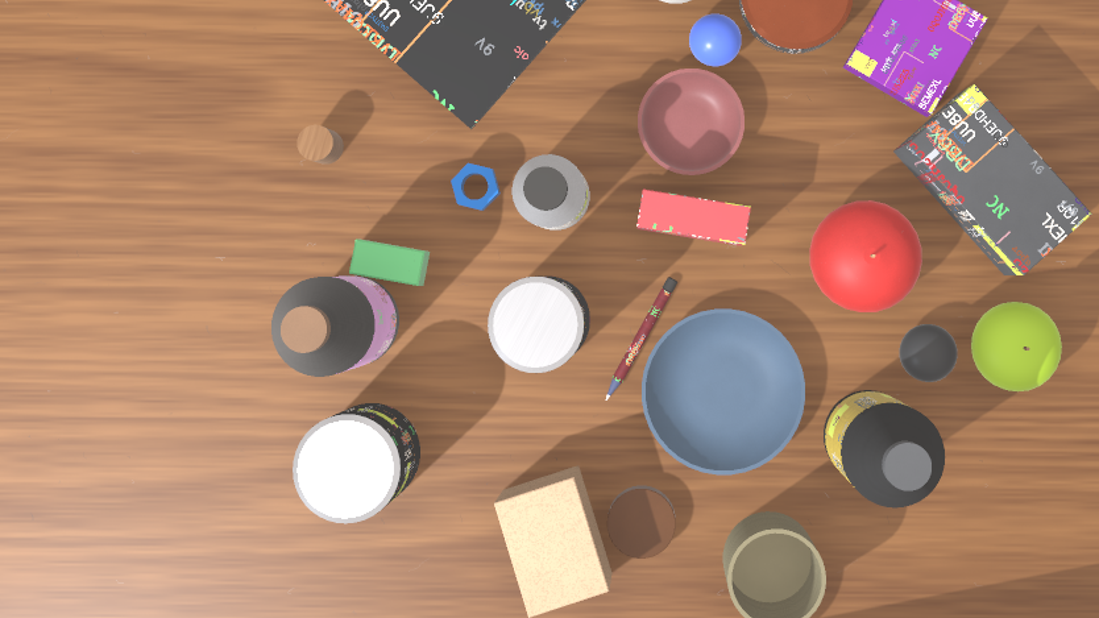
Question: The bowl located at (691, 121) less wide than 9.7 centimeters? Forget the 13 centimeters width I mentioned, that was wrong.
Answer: Yes.

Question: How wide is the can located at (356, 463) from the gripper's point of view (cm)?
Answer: 9.8

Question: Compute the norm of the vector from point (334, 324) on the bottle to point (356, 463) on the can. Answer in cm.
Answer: 11

